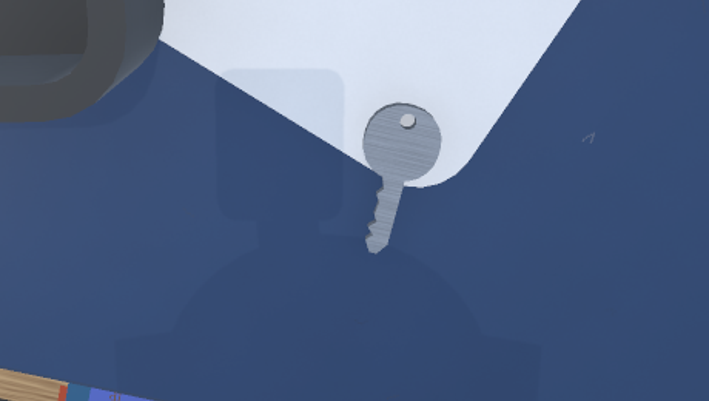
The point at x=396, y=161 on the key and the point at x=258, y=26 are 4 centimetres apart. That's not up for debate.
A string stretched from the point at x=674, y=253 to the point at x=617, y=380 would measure 3 centimetres.
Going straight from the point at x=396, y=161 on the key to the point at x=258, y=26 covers 4 centimetres.
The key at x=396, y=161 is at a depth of 21 centimetres.
